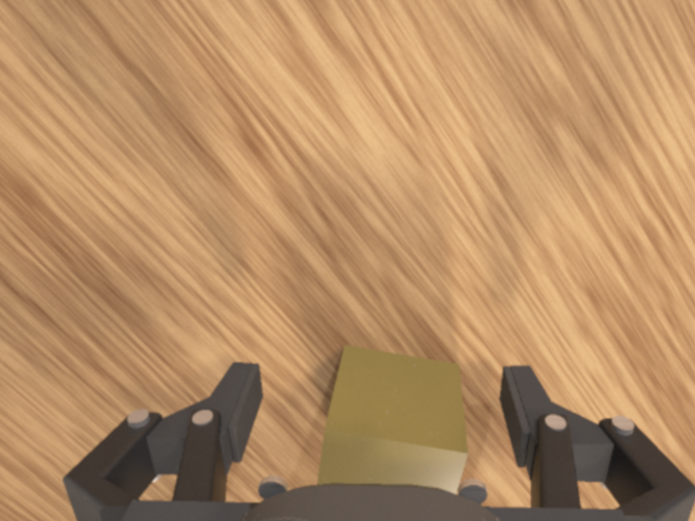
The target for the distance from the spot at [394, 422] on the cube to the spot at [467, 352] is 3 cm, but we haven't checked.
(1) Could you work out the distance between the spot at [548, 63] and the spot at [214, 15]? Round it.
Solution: They're about 8 cm apart.
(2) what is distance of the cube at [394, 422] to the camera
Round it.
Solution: It's about 14 cm away.
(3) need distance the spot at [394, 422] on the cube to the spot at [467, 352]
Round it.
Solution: Roughly 4 cm in a straight line.
